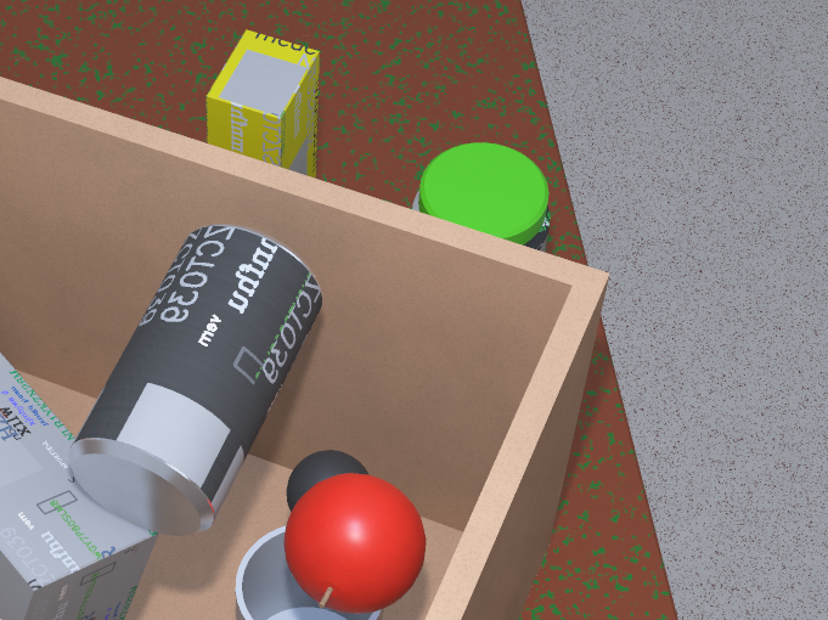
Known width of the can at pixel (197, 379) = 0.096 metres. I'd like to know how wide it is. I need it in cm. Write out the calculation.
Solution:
Actual span ~ 9.6 cm, as given
So the width is 9.6 cm.
